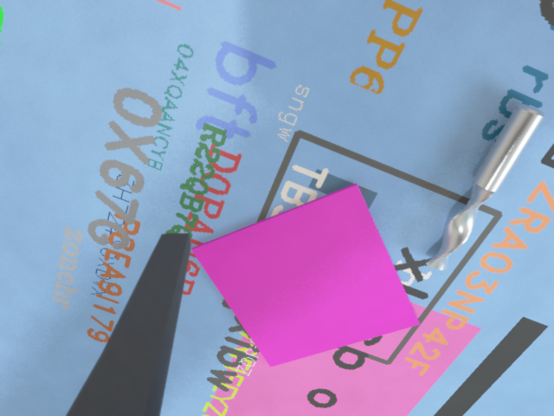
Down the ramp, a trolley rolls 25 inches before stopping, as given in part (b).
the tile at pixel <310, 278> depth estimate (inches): 8.9
